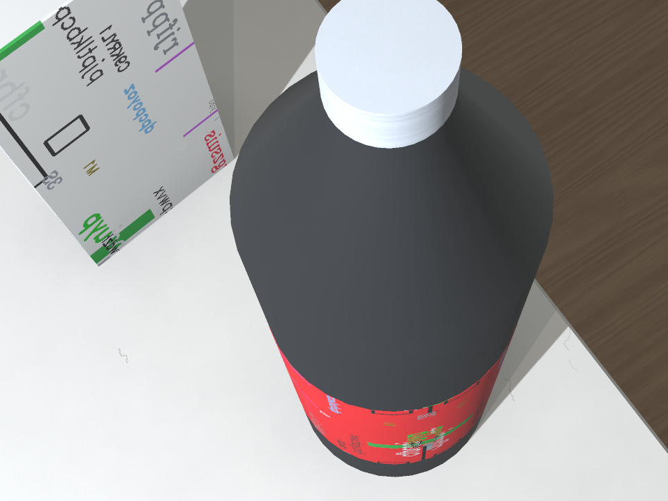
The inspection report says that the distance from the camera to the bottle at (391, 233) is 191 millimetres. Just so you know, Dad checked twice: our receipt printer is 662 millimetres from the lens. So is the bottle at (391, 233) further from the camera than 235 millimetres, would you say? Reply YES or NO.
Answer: NO
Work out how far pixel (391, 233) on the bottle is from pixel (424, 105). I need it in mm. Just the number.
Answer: 33
